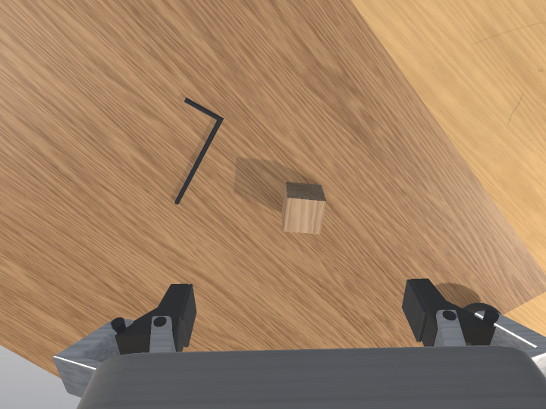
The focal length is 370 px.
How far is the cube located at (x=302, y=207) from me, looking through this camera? about 26.1cm
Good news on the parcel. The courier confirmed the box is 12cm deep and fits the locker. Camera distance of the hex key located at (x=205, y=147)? about 26.5cm
